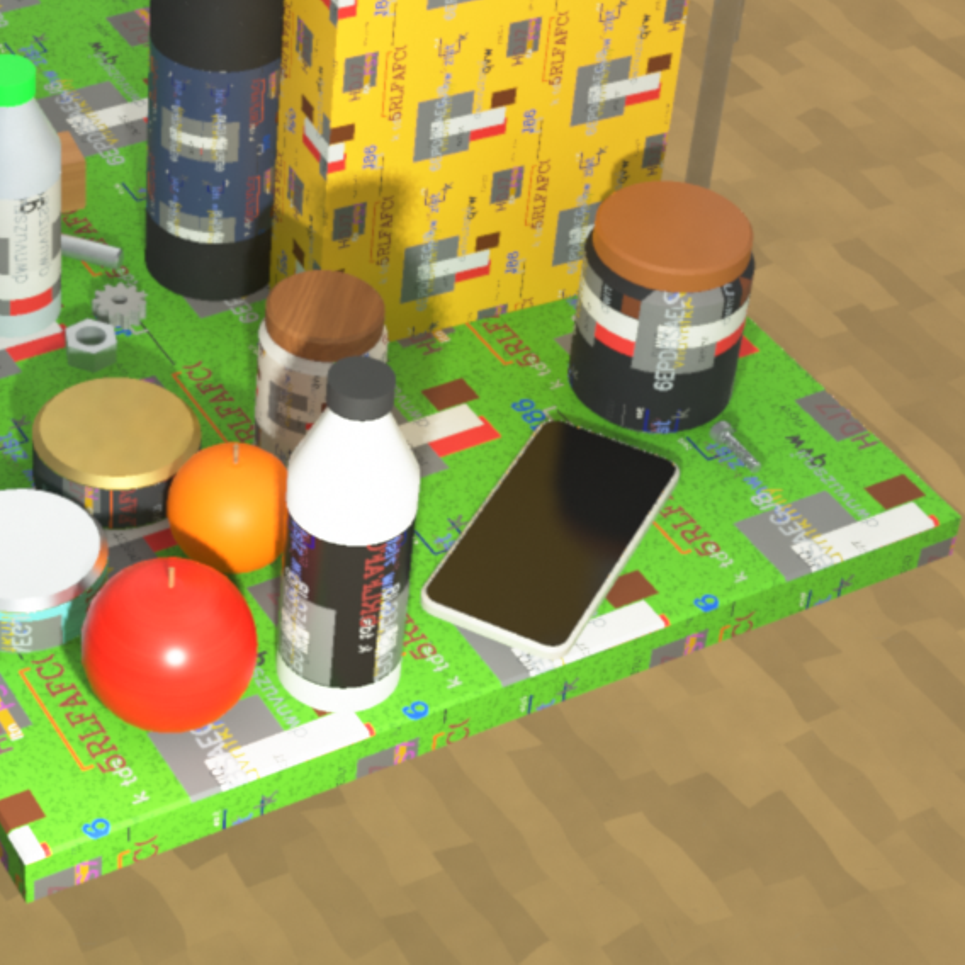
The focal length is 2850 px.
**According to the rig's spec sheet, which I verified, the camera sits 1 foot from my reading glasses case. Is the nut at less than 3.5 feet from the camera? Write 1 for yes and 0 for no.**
0

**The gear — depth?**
Looks like 5.1 feet.

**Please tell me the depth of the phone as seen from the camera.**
4.6 feet from the camera.

